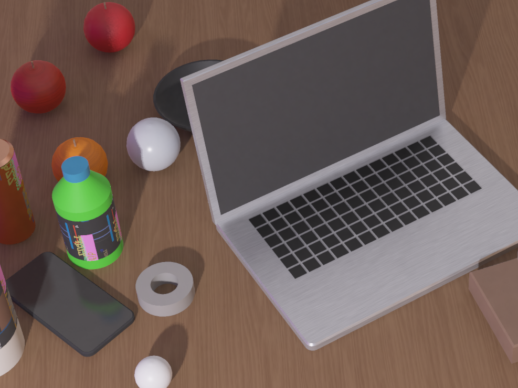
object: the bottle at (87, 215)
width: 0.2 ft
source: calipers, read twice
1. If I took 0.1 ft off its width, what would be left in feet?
0.1 ft
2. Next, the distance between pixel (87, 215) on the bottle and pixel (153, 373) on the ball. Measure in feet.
around 0.6 ft
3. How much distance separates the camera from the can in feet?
around 4.6 ft
